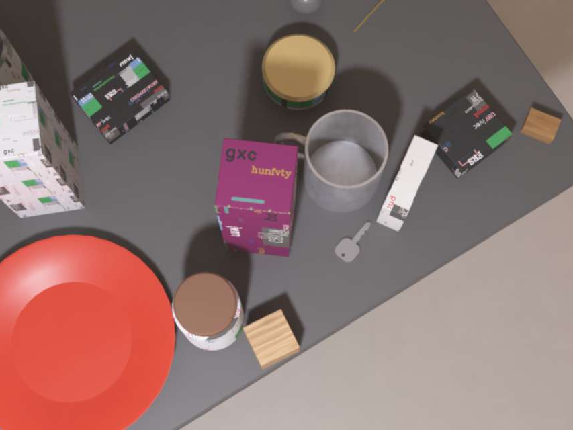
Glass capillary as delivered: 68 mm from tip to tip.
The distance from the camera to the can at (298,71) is 1114 mm.
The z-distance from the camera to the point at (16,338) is 1067 mm.
